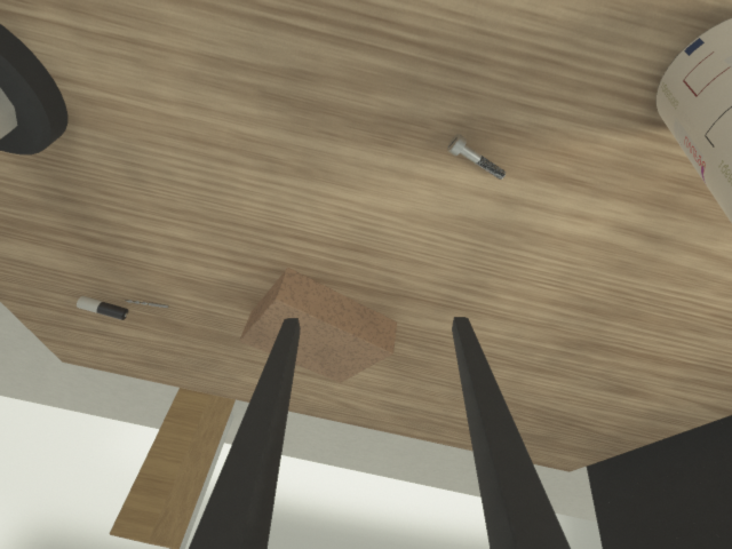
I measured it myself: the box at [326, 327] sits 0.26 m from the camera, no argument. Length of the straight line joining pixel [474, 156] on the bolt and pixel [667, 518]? 0.457 m
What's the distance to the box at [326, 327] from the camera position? 0.26 m
